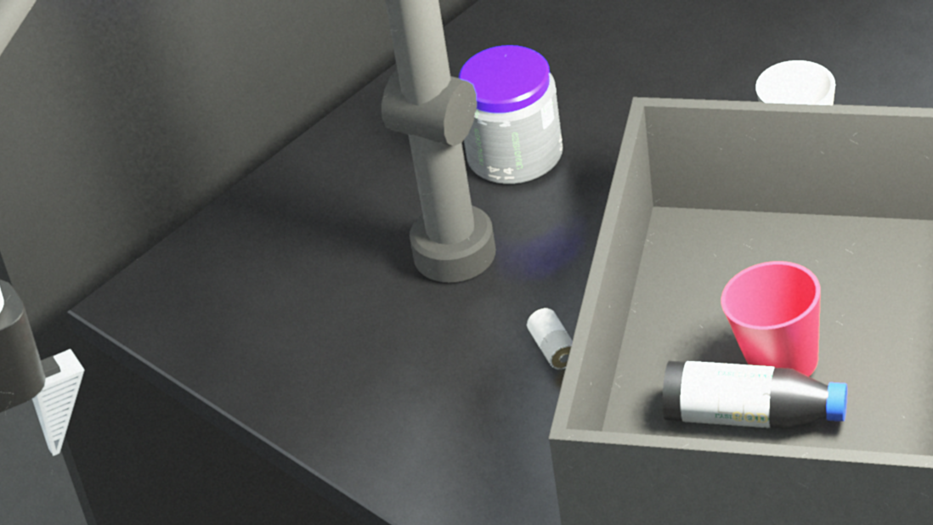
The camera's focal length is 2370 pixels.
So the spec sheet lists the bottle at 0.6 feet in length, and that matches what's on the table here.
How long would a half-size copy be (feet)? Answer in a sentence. That would be 0.3 feet.
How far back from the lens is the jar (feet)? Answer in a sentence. That's 8.8 feet.
